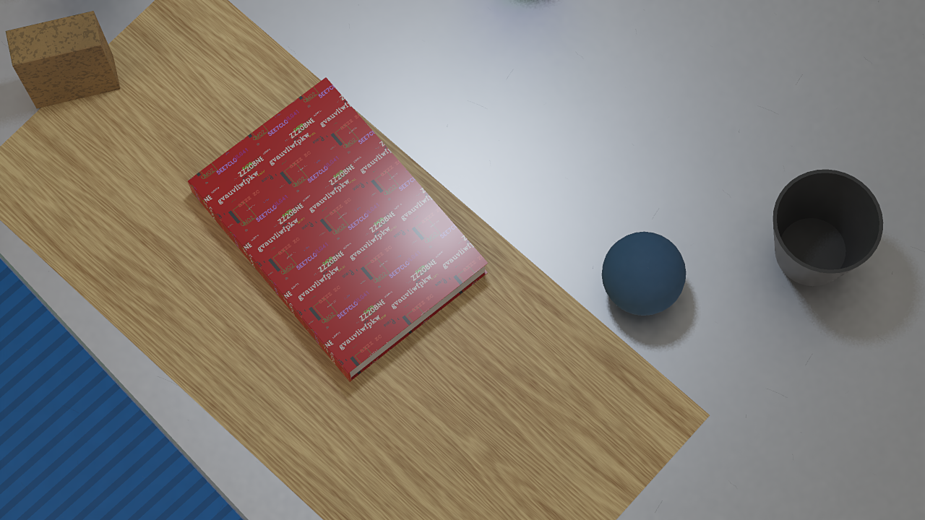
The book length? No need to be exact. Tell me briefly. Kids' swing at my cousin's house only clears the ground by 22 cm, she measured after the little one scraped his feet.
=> 21 cm.
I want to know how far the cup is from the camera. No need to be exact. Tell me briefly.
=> The camera is 157 cm from the cup.
